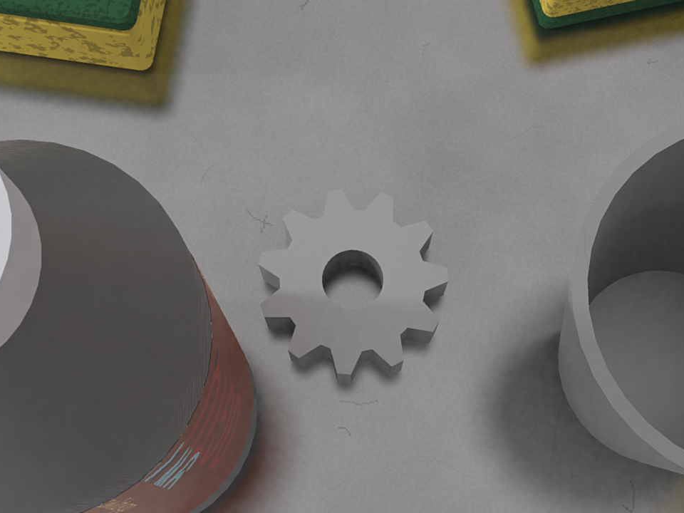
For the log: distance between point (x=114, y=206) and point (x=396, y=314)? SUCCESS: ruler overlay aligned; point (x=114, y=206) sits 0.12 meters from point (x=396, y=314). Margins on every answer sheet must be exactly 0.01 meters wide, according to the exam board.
No need to estimate: it's 0.12 meters.
